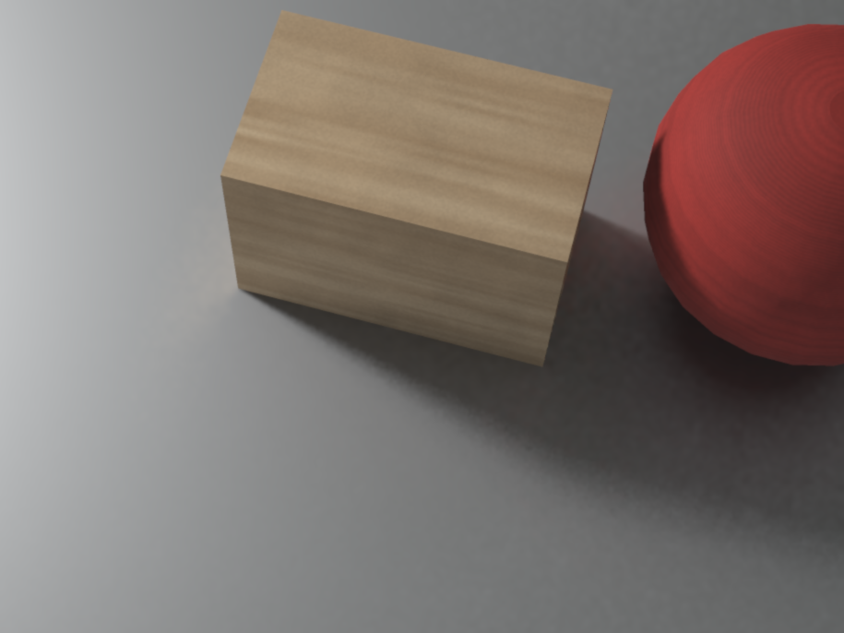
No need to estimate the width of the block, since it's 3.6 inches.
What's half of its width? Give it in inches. 1.8 inches
